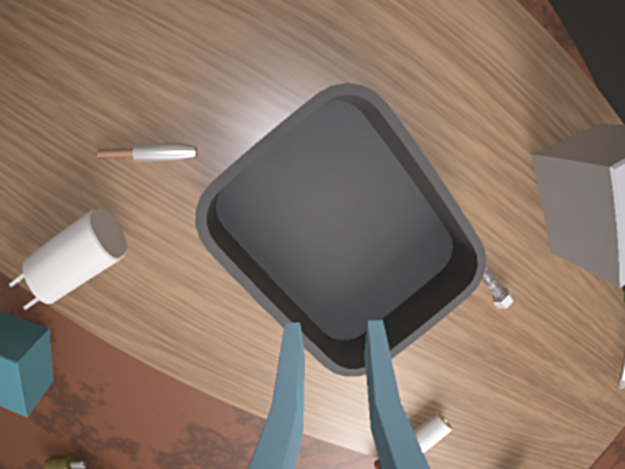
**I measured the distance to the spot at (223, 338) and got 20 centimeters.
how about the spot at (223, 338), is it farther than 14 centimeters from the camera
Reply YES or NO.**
YES.

